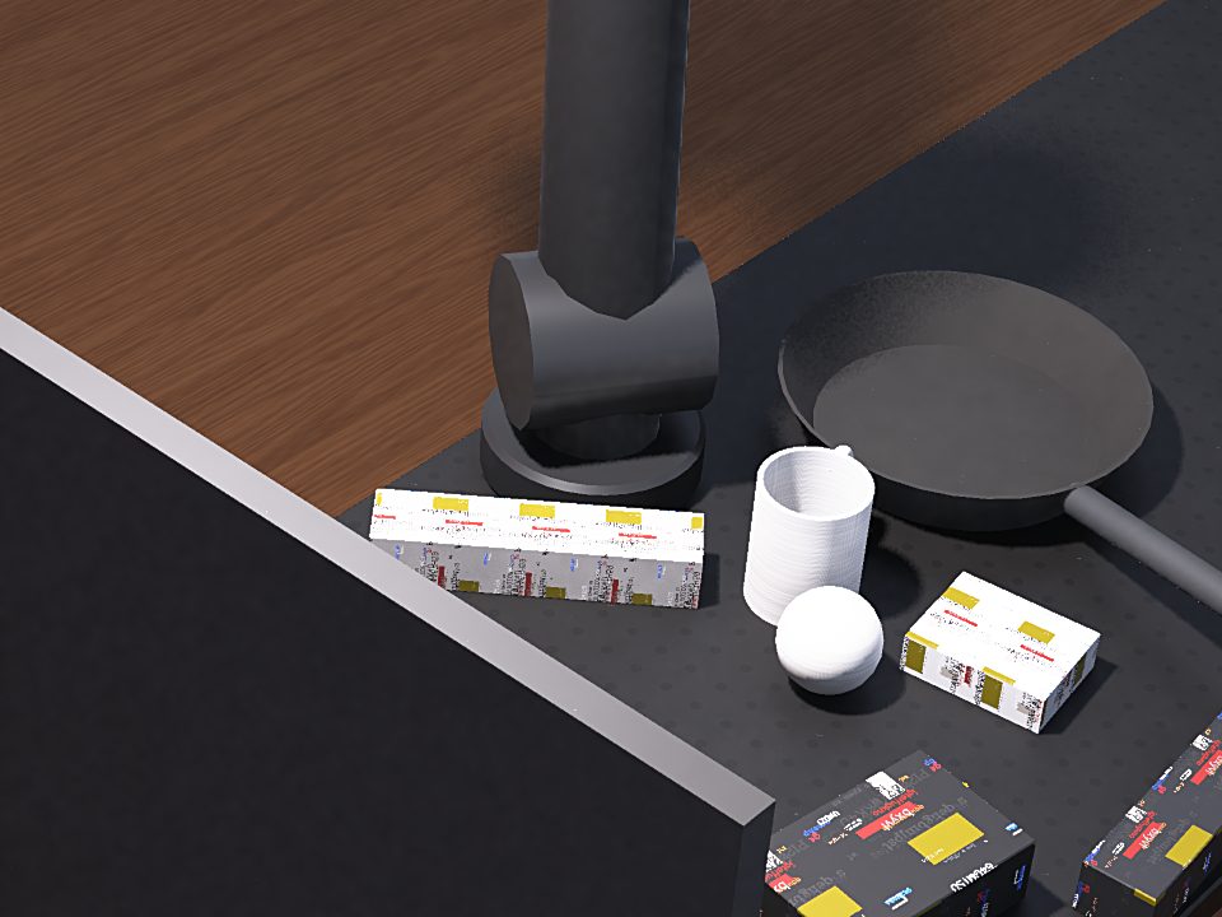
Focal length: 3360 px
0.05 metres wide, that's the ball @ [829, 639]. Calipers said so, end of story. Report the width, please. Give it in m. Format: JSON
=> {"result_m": 0.05}
